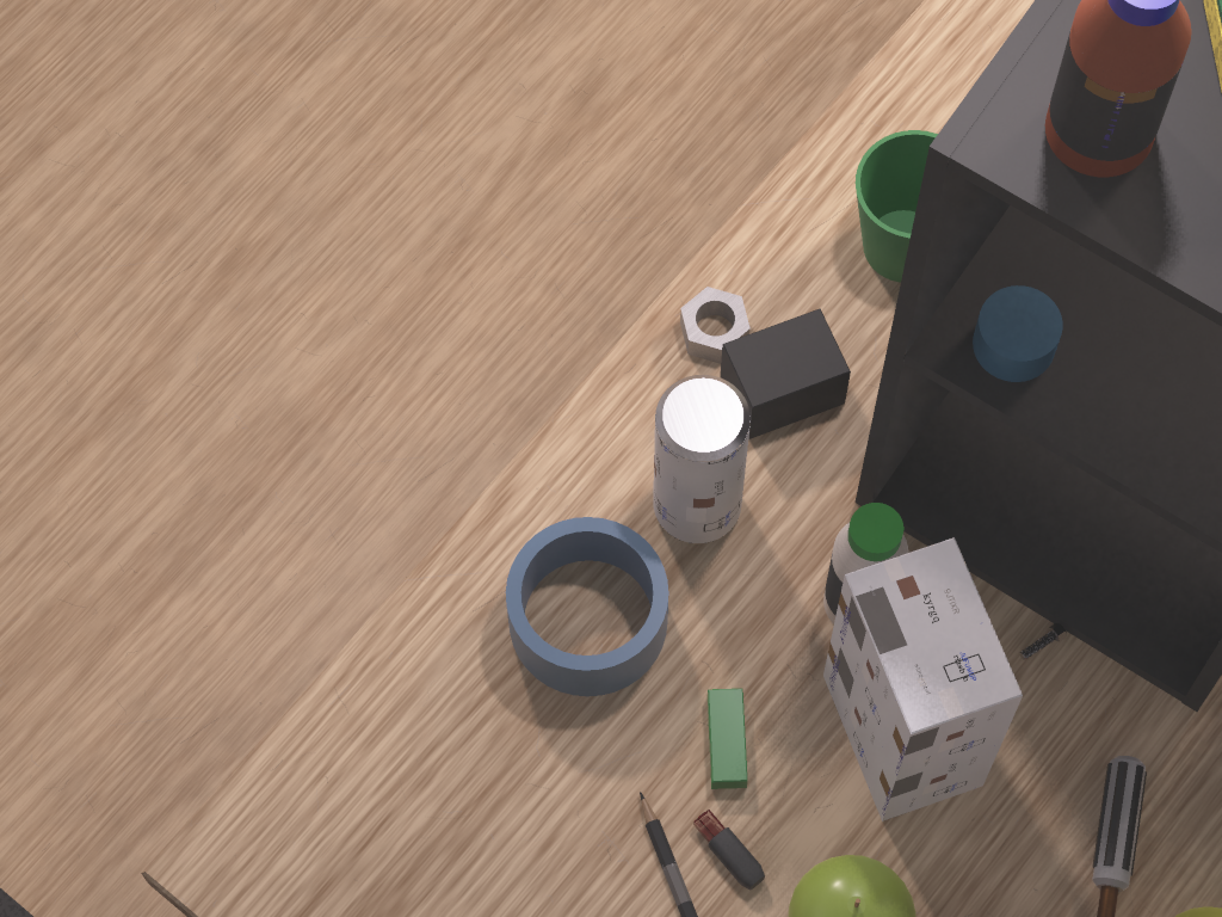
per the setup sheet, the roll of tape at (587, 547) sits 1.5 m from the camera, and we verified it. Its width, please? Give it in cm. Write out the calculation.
Depth = 150.0 cm (your figure)
Opposite edges: (507, 606), (667, 606)
Span in the image = 667 - 507 = 160 px
Focal length ≈ 2660 px
Actual span = depth * span in the image / focal length = 150.0 * 160 / 2660 = 9.0 cm
